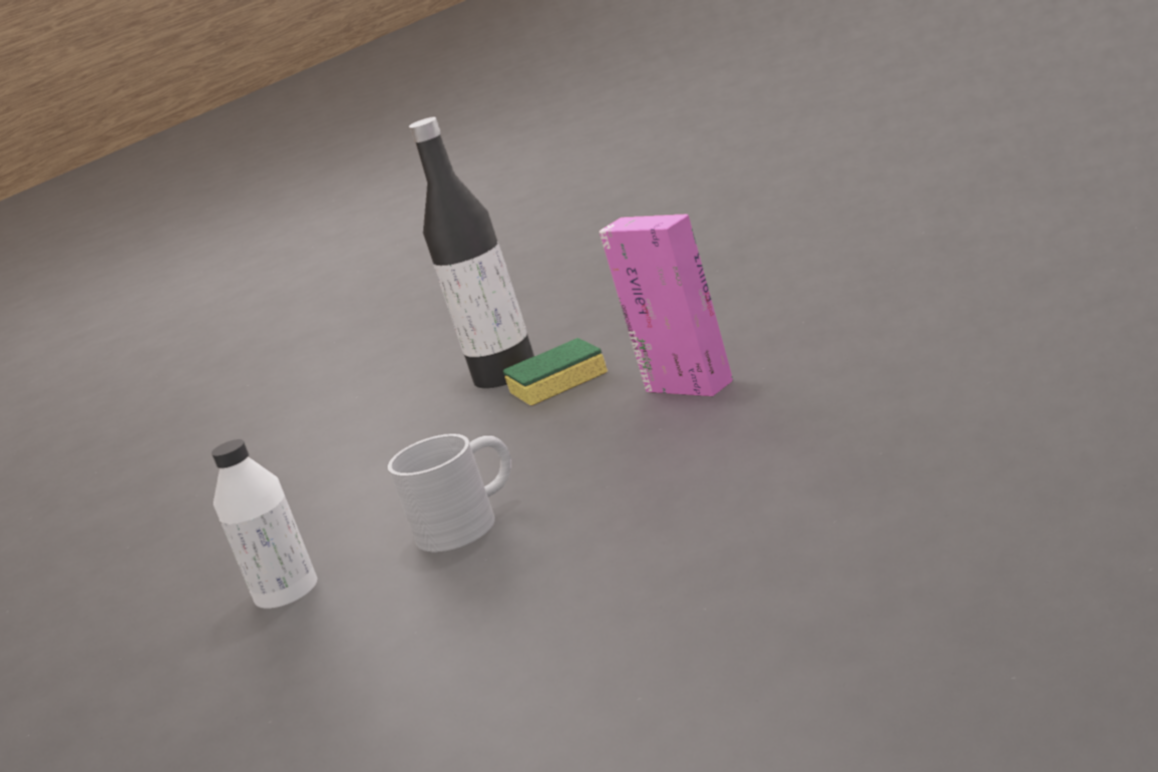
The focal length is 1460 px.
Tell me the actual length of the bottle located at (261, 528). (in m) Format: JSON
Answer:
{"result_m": 0.15}
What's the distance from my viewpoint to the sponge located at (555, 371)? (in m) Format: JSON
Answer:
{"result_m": 1.55}
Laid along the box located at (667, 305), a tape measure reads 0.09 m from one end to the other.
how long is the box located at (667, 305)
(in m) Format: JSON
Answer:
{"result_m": 0.09}
